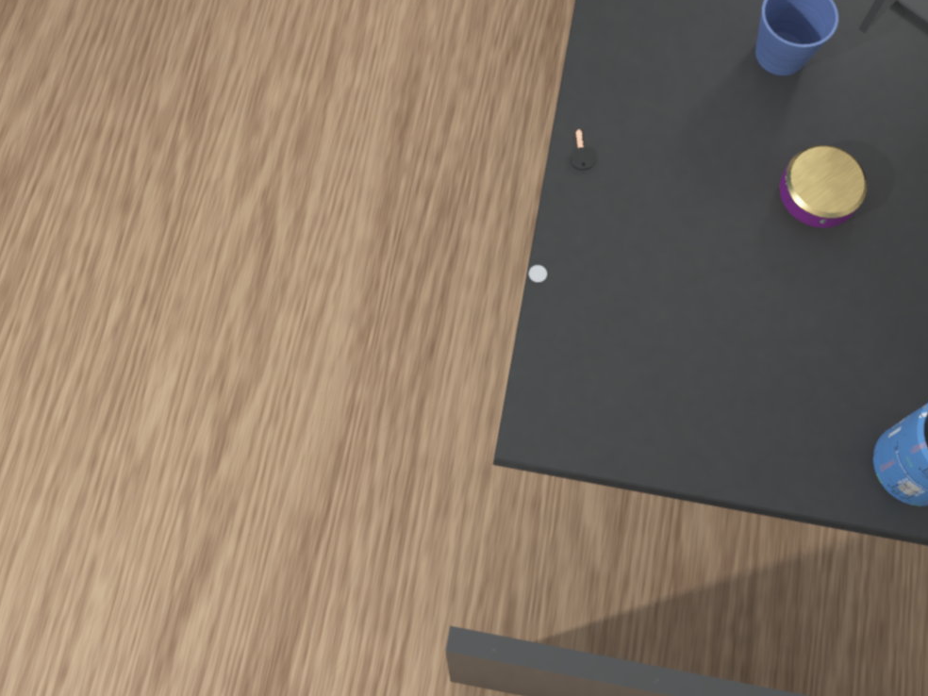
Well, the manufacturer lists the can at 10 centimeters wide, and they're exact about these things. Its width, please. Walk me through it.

True span ≈ 10.0 cm (your figure)
There's nothing to calculate: the width is 10.0 cm.
